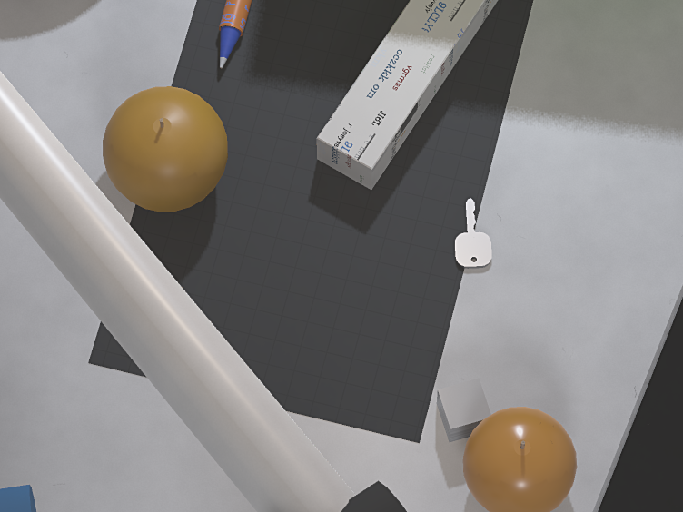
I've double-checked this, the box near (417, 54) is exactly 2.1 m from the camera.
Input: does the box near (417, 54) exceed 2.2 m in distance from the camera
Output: No
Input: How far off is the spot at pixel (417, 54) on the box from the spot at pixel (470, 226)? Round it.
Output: I get 0.1 m.
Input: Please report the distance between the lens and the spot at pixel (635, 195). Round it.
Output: 2.1 m from the camera.
